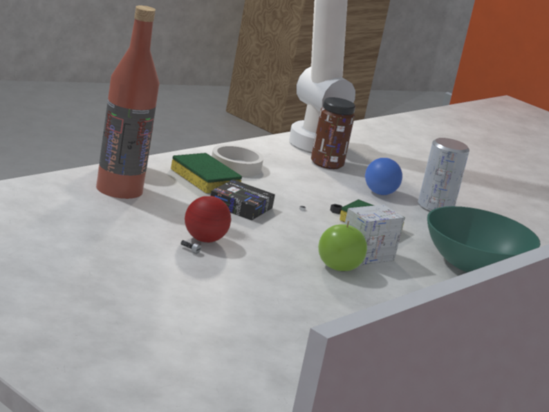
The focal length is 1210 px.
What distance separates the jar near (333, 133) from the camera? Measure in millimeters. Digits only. 2205
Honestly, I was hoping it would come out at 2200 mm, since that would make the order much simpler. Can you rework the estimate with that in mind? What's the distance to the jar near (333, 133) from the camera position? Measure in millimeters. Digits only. 2205
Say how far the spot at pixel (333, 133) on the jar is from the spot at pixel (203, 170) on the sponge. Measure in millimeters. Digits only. 292
